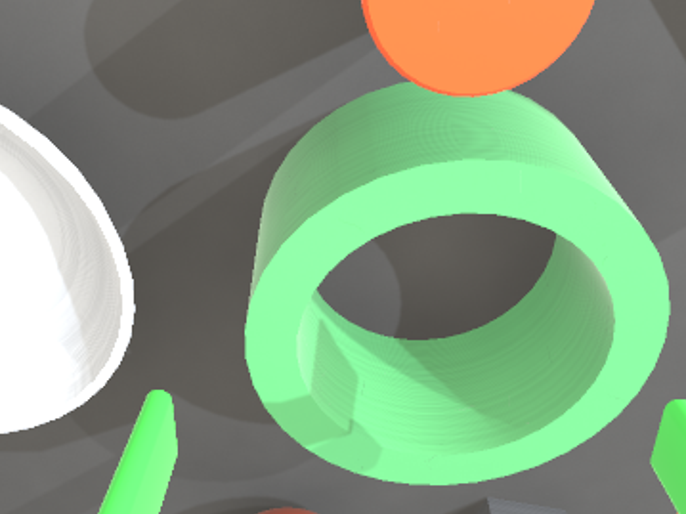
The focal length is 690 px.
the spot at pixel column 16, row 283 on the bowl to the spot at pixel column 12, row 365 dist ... 2.5 centimeters
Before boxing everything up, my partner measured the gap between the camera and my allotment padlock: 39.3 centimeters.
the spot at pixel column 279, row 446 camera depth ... 25.6 centimeters
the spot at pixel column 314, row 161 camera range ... 16.8 centimeters
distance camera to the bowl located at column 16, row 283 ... 20.8 centimeters
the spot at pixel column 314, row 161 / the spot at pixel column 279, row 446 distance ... 12.9 centimeters
